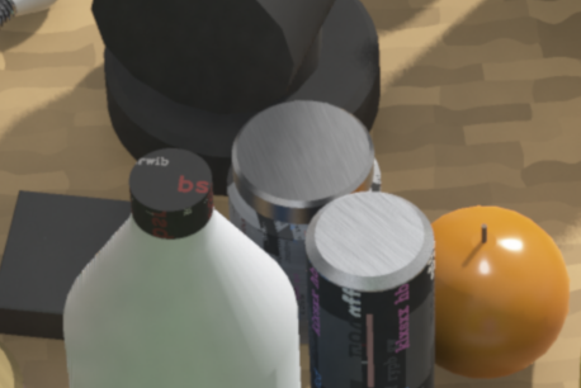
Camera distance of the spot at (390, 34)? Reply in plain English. In camera coordinates, the spot at (390, 34) has a depth of 2.03 meters.
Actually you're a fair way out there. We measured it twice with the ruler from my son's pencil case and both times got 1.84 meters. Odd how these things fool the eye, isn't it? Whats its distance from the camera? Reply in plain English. The depth at the spot at (390, 34) is 1.84 meters.
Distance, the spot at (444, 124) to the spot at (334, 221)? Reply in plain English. The direct distance between the spot at (444, 124) and the spot at (334, 221) works out to 0.2 meters.
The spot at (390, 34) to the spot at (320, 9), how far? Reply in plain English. From the spot at (390, 34) to the spot at (320, 9) it is 0.12 meters.
